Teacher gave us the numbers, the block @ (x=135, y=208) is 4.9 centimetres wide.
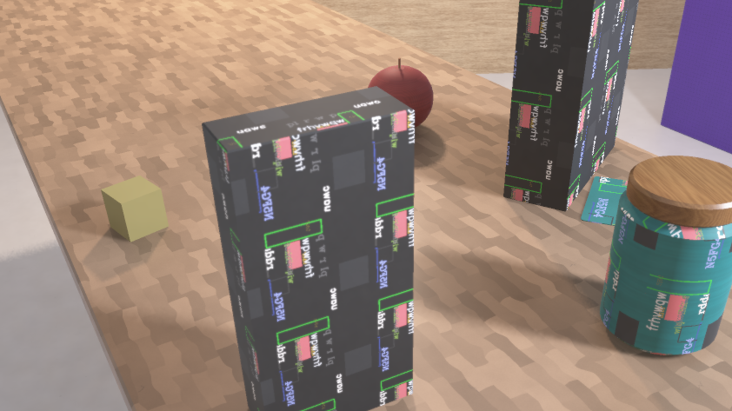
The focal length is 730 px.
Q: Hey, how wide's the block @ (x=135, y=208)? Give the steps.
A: Actual size ~ 4.9 cm (from the question)
Answer: 4.9 cm
